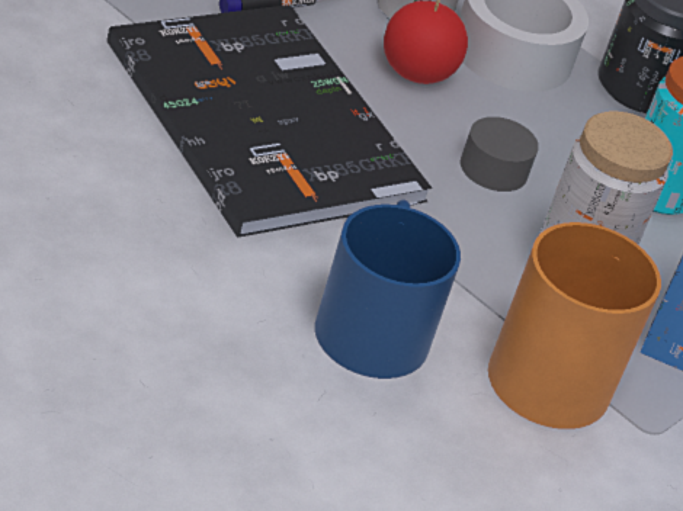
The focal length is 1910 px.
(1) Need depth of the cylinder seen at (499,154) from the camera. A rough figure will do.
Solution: I'd estimate 5 feet.
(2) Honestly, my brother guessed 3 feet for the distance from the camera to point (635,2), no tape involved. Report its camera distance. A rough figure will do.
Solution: 5 feet or so.
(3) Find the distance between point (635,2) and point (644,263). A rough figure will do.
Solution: Straight line: 1 foot.
